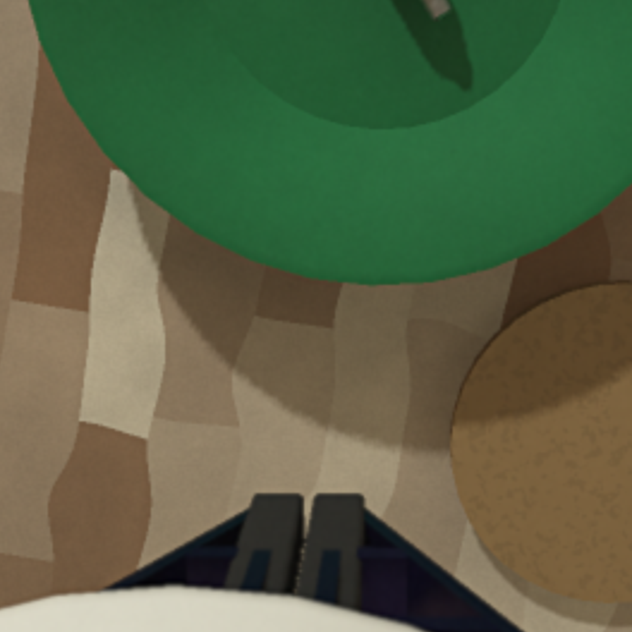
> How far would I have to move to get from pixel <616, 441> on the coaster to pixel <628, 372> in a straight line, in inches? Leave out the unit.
0.7
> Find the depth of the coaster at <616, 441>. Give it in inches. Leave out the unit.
9.2
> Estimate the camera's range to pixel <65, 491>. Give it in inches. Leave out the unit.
9.9
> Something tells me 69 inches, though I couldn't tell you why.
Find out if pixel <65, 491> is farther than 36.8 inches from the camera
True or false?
false
